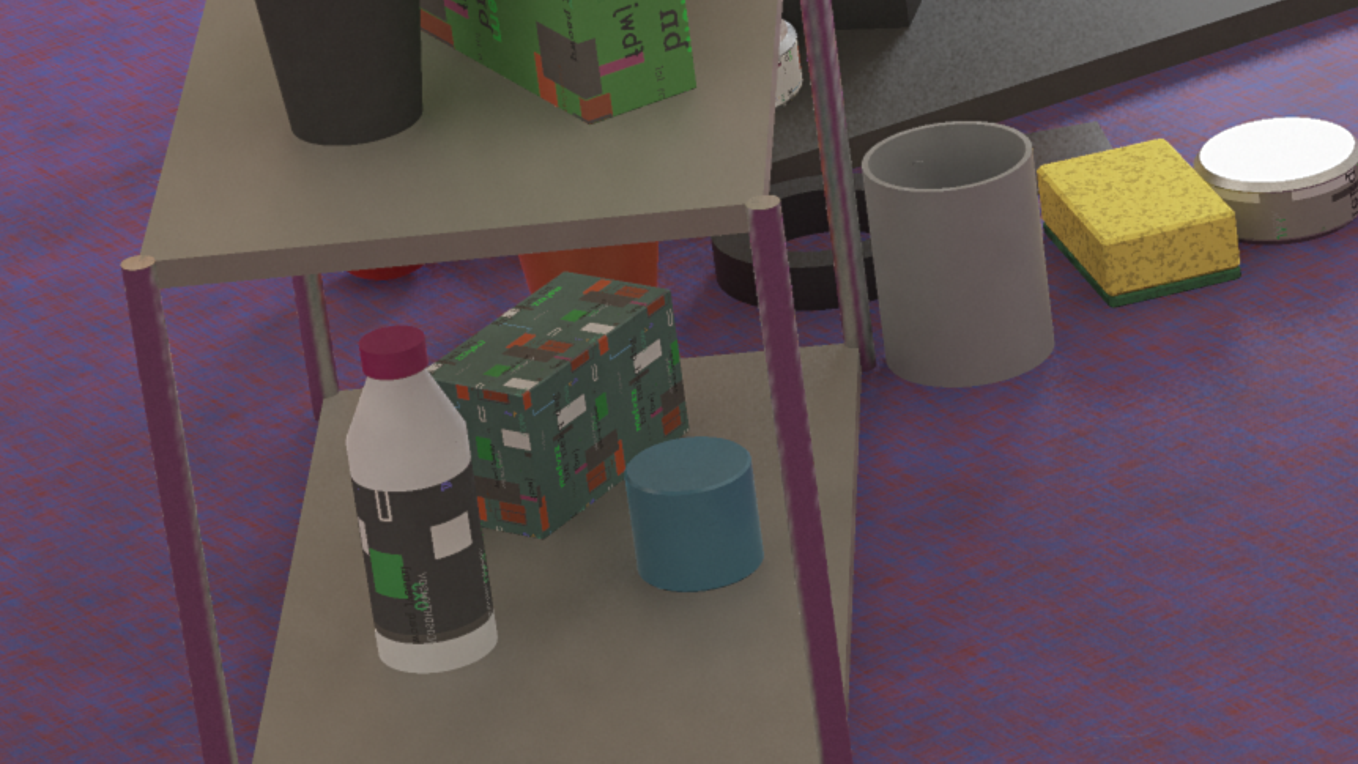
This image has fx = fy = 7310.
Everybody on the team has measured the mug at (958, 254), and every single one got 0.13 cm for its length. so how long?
It looks closer to 0.13 meters, so I'd double-check that 0.13 cm.

